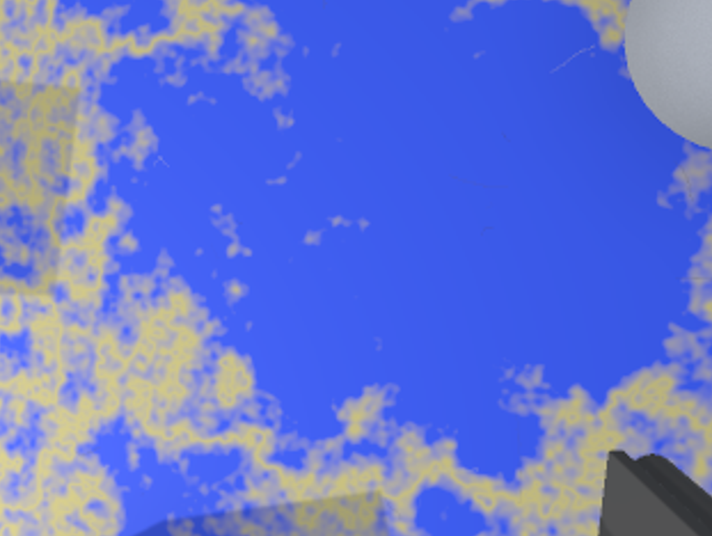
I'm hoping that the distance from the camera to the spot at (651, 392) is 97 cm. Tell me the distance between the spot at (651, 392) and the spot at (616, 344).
1.7 cm.
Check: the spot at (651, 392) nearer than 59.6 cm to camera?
Yes.
